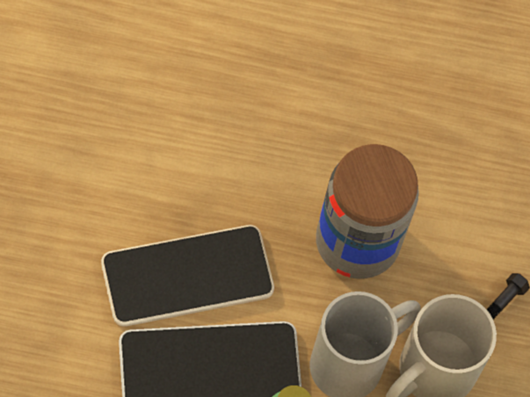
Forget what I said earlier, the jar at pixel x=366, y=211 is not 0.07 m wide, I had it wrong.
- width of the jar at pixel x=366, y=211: 0.08 m
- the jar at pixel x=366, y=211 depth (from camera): 1.76 m
